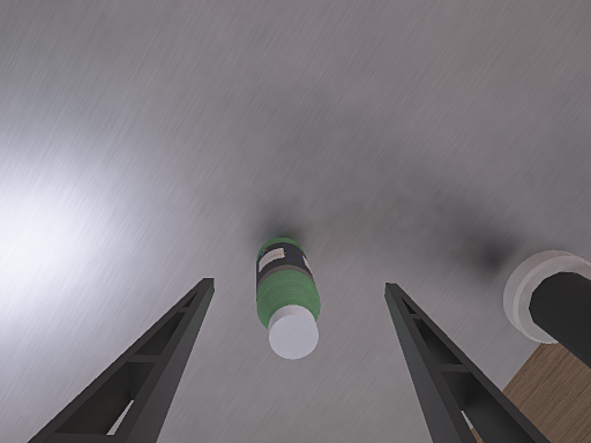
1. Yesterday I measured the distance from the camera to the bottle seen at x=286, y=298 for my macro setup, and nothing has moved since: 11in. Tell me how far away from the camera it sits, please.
11in
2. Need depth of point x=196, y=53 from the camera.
~13.5in
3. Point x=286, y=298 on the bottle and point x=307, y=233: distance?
~4.6in
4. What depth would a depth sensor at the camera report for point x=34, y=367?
~15.7in
